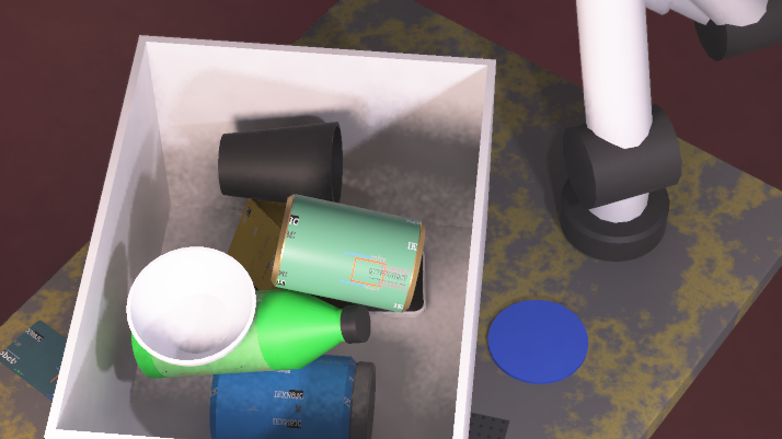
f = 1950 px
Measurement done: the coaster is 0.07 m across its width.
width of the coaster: 0.07 m
